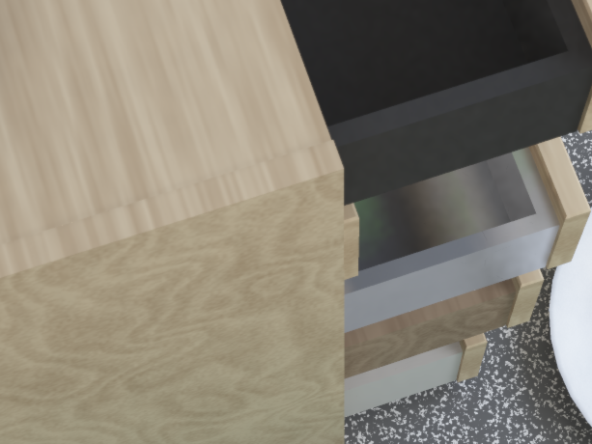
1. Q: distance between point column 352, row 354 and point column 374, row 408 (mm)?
about 136 mm
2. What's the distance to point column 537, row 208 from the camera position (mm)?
about 740 mm
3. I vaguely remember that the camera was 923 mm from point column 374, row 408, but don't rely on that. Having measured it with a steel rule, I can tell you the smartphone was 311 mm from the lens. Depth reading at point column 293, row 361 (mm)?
about 731 mm
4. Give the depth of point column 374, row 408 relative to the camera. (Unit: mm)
about 952 mm
